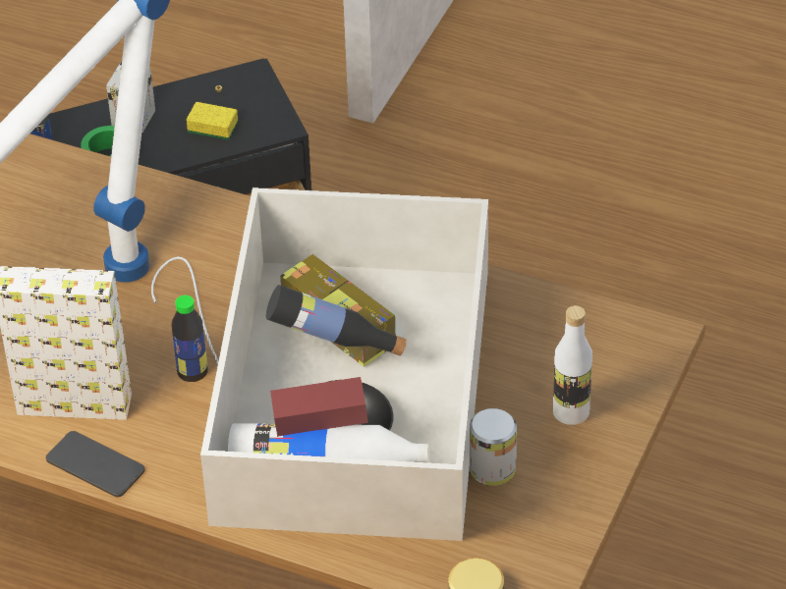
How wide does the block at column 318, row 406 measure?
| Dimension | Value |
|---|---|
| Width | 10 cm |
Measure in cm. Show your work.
Real size = 10.0 cm (from the question)
So the width is 10.0 cm.
